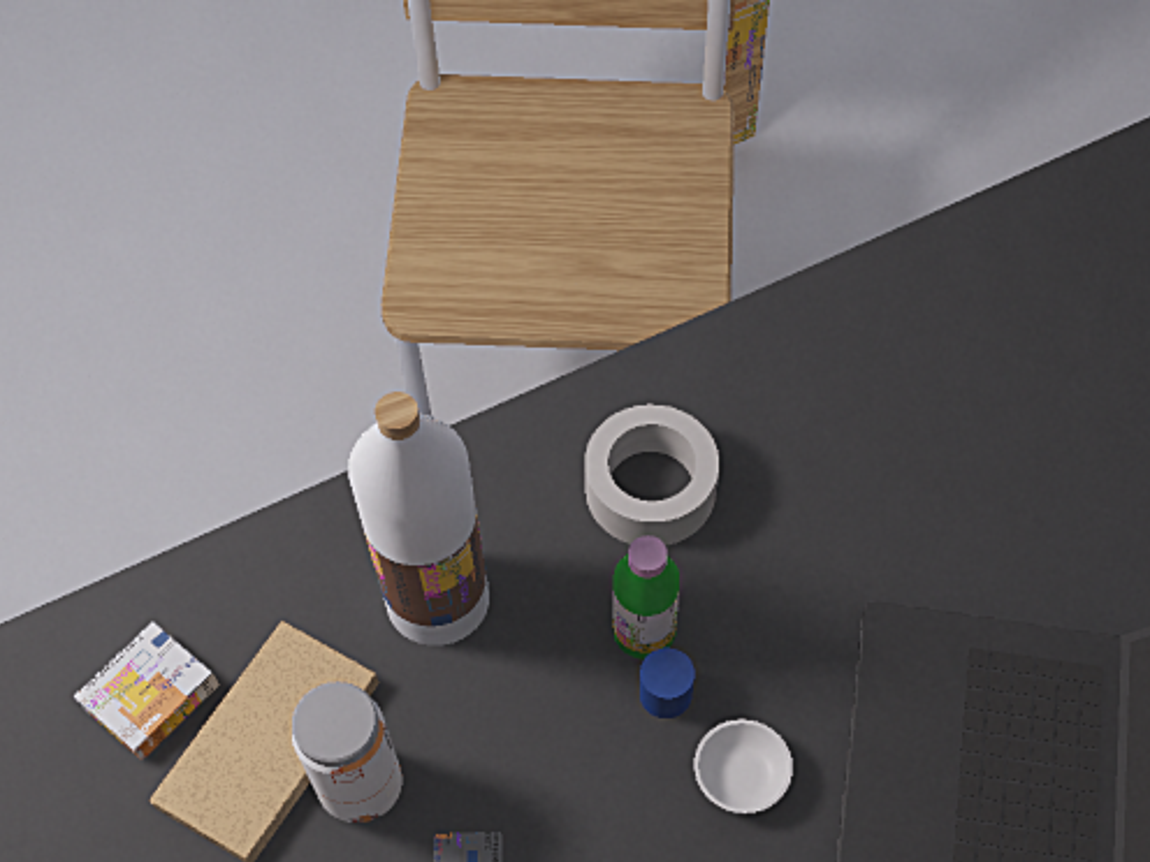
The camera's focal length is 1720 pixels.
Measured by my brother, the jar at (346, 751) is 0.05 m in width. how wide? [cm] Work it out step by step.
Physical span = 5.0 cm (from the question)
There's nothing to calculate: the width is 5.0 cm.
